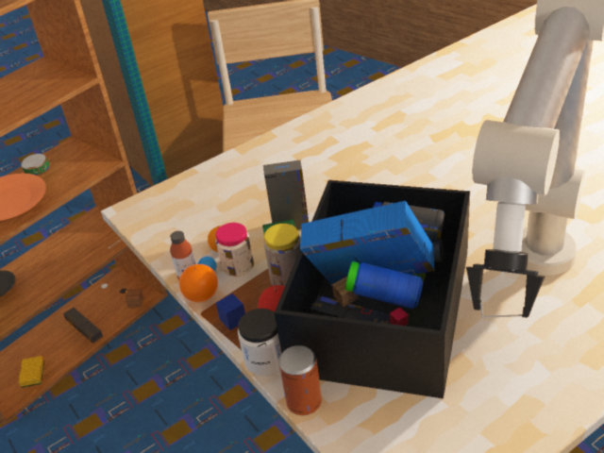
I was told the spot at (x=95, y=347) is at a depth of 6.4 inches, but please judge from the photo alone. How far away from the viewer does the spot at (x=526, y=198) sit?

45.4 inches

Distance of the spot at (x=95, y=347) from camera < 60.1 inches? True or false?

false

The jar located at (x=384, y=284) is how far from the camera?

55 inches

